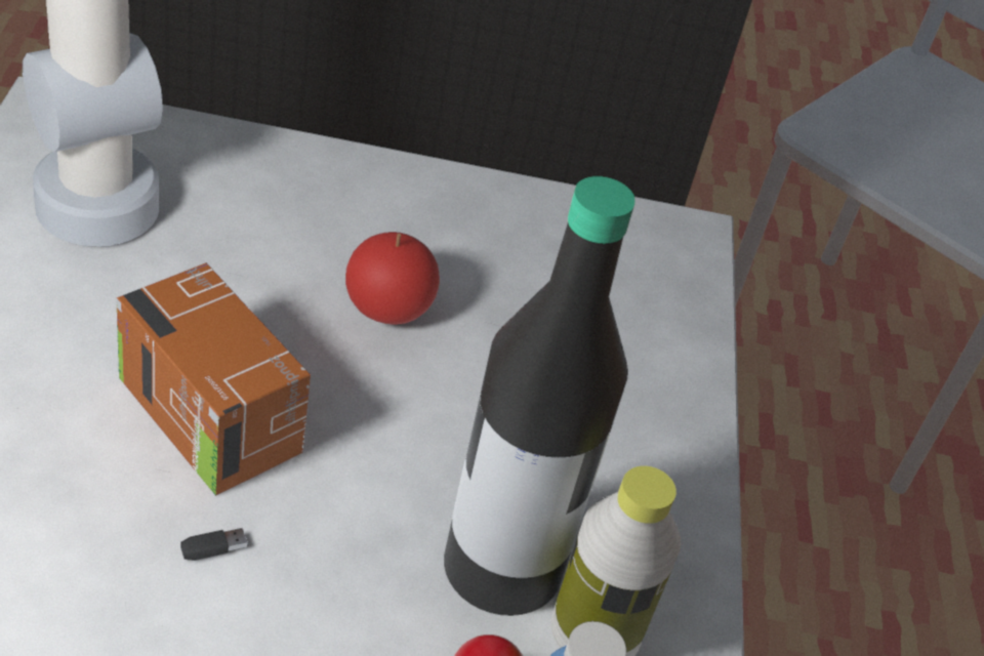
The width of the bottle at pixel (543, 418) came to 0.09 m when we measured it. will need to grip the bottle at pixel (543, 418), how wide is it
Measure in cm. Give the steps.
Physical span = 9.0 cm (from the question)
No estimate is needed, so the answer is 9.0 cm.
